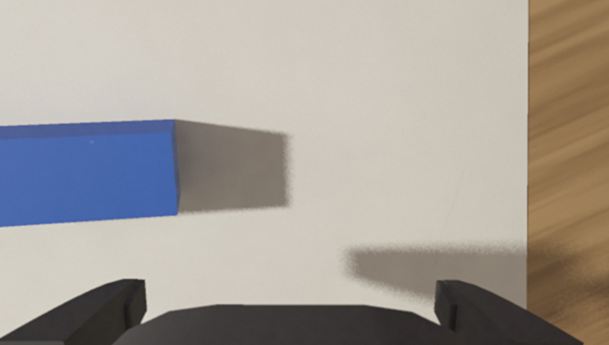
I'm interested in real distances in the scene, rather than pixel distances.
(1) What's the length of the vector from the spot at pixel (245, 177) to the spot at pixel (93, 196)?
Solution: 2.2 inches
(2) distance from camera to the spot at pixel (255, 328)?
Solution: 3.6 inches
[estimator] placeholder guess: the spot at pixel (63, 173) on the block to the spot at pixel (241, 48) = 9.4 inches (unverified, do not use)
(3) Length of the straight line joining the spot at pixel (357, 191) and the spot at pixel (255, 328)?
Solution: 5 inches
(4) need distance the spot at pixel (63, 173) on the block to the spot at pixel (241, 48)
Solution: 2.8 inches
